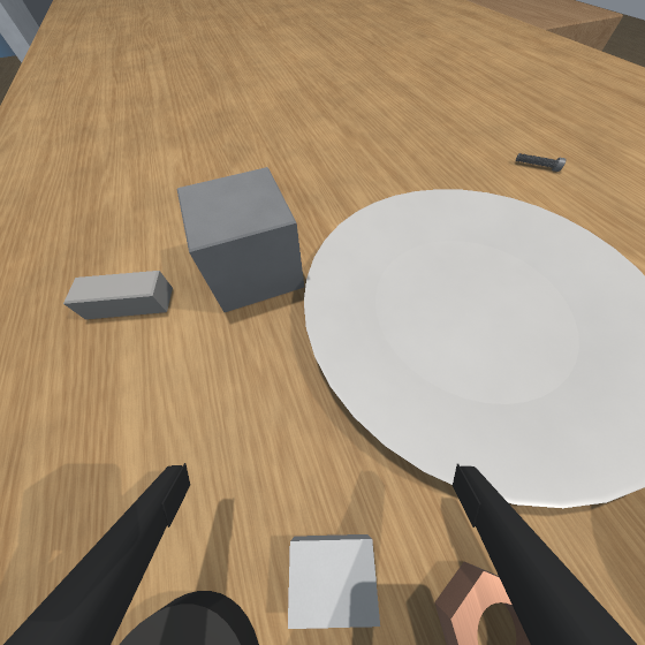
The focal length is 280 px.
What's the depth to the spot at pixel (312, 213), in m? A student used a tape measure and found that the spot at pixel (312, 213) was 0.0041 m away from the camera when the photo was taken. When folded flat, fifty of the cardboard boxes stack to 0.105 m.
It looks closer to 0.27 m, so I'd double-check that 0.0041 m.
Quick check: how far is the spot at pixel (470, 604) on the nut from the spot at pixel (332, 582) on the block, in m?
Around 0.055 m.
